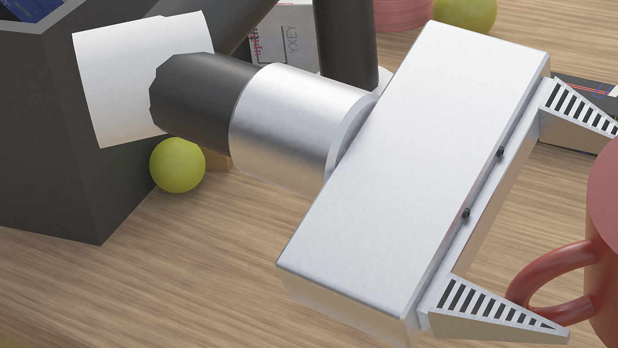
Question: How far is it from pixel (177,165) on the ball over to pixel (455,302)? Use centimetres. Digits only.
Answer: 37.2

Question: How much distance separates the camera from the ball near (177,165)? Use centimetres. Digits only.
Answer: 72.6

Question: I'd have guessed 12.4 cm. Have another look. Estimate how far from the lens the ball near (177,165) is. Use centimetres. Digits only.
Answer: 72.6

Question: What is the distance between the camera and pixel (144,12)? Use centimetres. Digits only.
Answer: 71.6

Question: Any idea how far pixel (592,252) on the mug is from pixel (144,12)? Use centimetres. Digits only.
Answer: 43.9

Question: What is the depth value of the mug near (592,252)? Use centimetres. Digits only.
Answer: 37.2

